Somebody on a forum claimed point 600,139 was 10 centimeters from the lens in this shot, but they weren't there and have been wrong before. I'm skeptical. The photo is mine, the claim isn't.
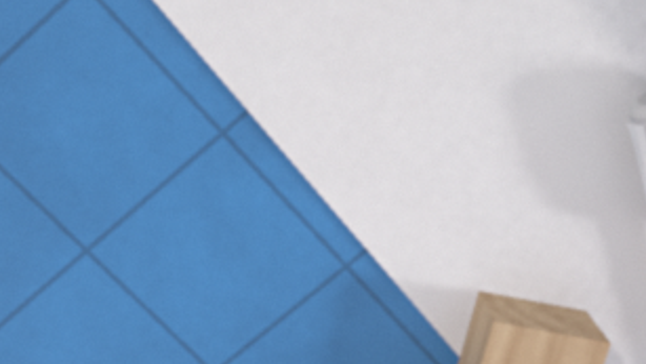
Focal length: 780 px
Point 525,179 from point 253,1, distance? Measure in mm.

101 millimeters

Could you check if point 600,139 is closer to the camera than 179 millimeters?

no

